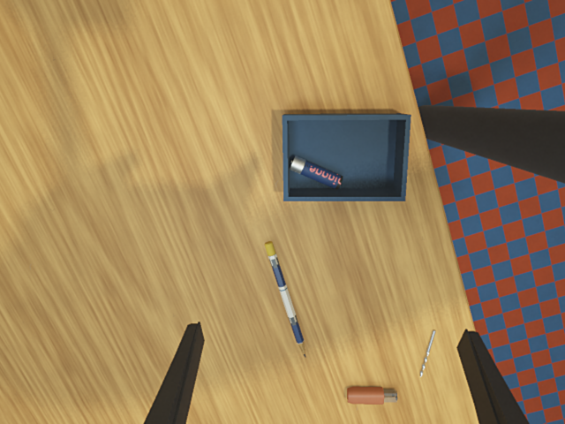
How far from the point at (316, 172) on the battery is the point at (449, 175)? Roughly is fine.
Approx. 37 in

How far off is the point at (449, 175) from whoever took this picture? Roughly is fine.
Approx. 47 in

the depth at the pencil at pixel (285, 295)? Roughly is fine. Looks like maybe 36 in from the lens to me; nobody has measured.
Approx. 17 in

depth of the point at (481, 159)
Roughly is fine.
Approx. 46 in

